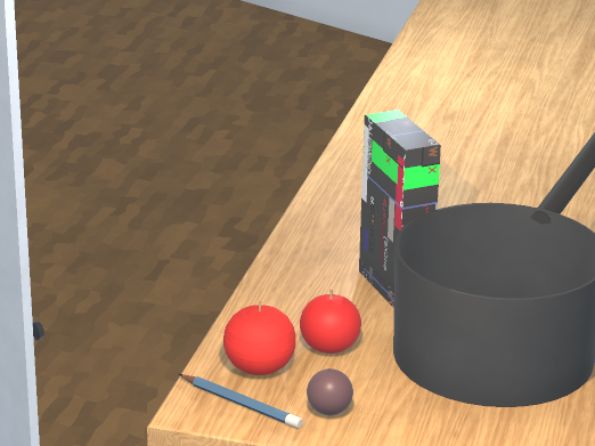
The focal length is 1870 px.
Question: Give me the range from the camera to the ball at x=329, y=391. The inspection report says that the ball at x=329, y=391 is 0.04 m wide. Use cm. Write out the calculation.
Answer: Real size ≈ 4.0 cm, as given
Endpoints: (307, 391), (352, 391)
Size in the image = 352 - 307 = 45 px
Distance from the camera = focal length * real size / size in the image = 1870 * 4.0 / 45 = 166.2 cm
